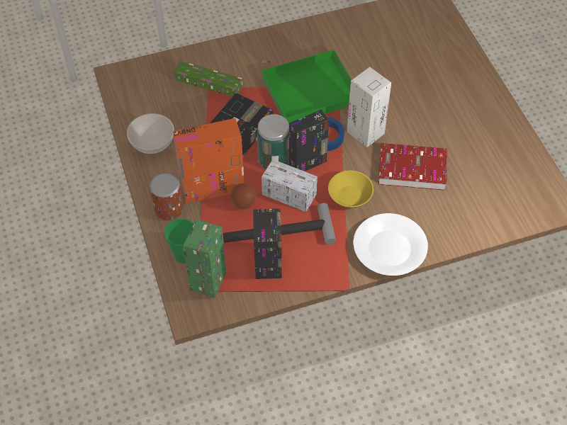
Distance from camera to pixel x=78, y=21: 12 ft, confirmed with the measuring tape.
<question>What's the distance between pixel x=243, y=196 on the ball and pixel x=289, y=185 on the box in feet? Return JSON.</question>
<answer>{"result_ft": 0.4}</answer>
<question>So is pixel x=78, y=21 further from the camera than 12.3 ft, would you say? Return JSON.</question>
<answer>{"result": false}</answer>
